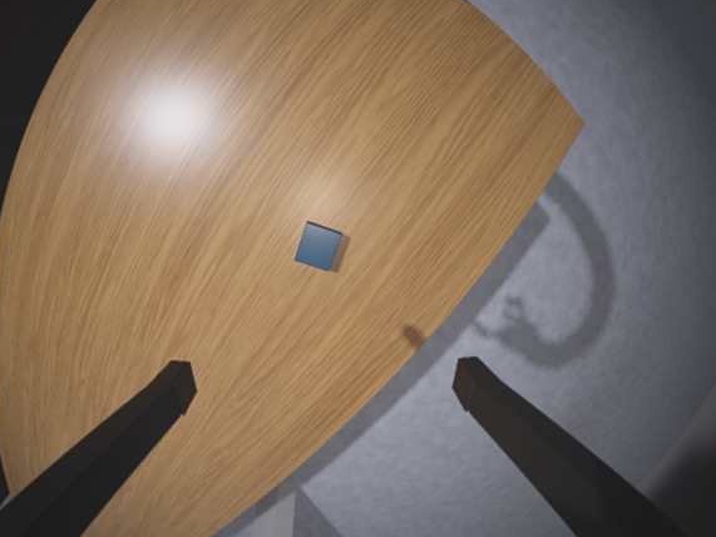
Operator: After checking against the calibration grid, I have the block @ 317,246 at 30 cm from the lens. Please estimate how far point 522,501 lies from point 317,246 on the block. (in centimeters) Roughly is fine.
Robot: about 248 cm
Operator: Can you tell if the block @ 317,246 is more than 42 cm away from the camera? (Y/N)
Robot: N
